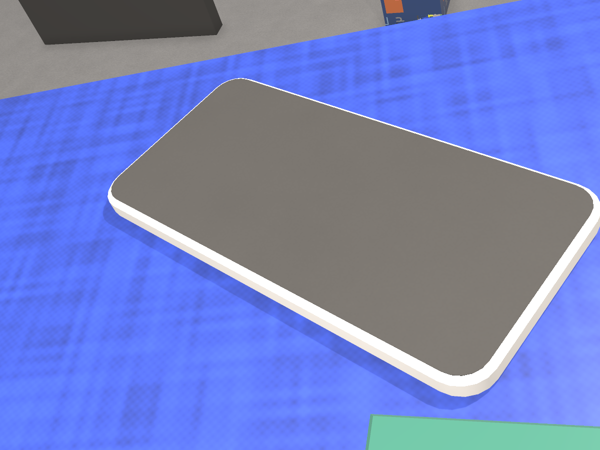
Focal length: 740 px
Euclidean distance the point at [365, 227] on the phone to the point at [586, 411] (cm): 7.8
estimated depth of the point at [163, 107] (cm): 30.1
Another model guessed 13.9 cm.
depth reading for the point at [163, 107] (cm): 30.1
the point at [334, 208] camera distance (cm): 22.6
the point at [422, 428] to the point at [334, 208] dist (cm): 8.5
